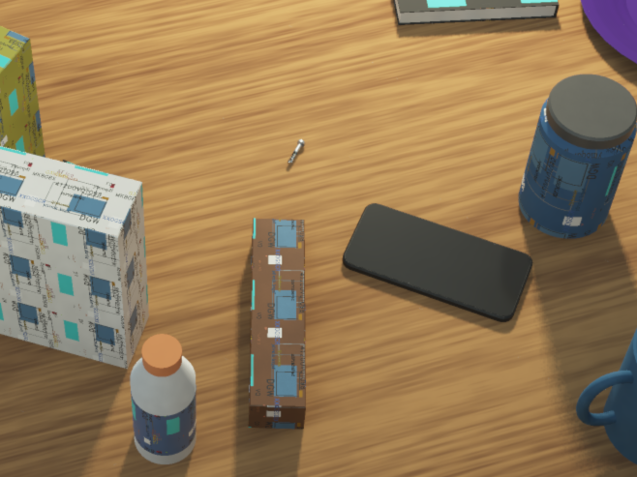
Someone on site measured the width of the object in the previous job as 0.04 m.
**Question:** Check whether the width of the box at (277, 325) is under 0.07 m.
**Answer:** Yes

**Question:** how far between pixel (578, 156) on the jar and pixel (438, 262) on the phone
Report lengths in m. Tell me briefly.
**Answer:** The distance from pixel (578, 156) on the jar to pixel (438, 262) on the phone is 0.16 m.

